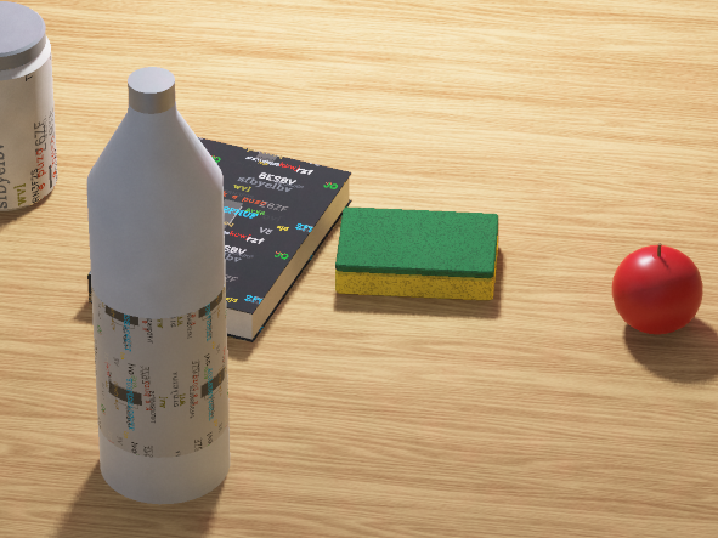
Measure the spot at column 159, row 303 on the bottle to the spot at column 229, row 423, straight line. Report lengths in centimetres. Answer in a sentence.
Going straight from the spot at column 159, row 303 on the bottle to the spot at column 229, row 423 covers 14 cm.
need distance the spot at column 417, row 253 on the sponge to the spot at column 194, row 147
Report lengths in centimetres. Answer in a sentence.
The 3D distance between the spot at column 417, row 253 on the sponge and the spot at column 194, row 147 comes to 35 cm.
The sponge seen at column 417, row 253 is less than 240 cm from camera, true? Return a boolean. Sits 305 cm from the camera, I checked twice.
false
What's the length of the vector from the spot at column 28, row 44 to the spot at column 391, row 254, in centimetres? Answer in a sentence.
Measured in 3D, the distance from the spot at column 28, row 44 to the spot at column 391, row 254 is 30 cm.
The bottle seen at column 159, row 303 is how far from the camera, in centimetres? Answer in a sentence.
The range from the camera to the bottle seen at column 159, row 303 is 277 cm.
